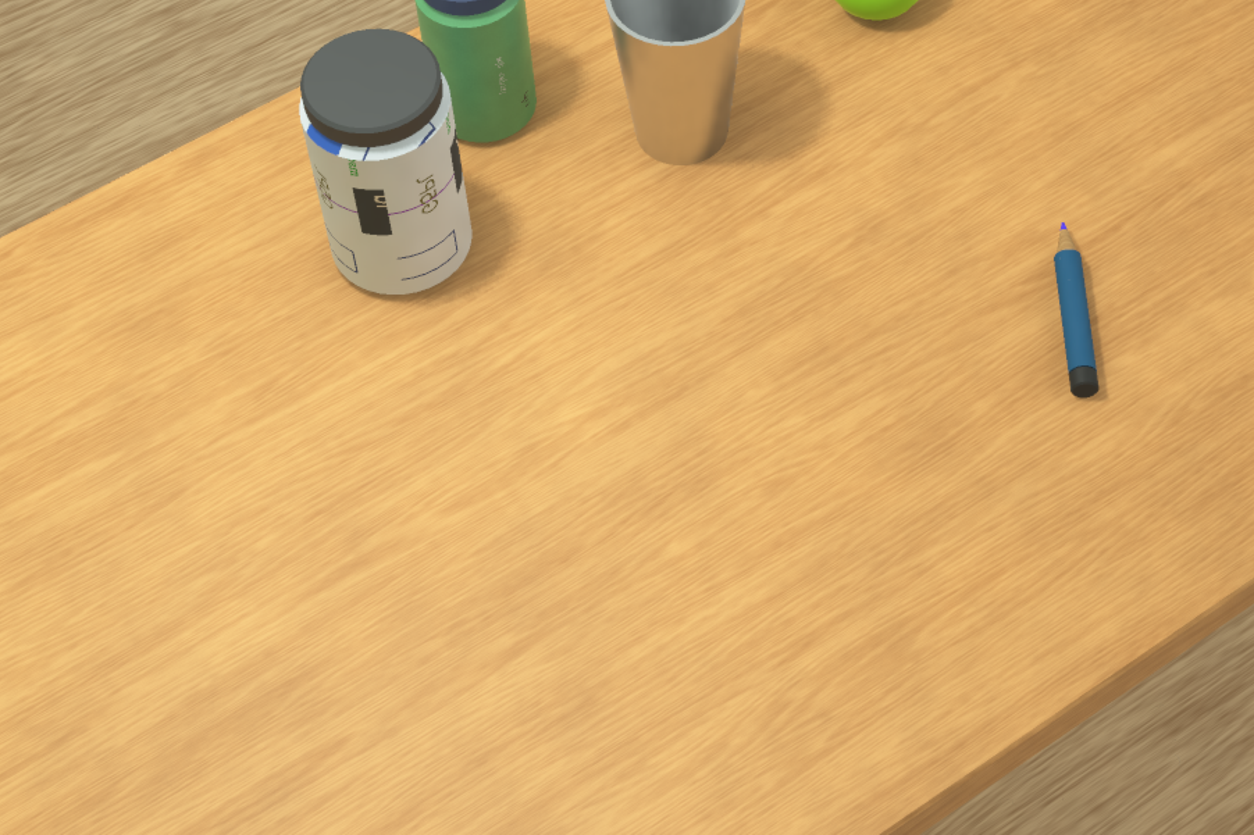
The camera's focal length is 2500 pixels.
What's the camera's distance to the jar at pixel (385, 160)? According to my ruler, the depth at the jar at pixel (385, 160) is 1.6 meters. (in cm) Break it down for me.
Distance from the camera ≈ 160.0 cm (given)
No estimate is needed, so the answer is 160.0 cm.
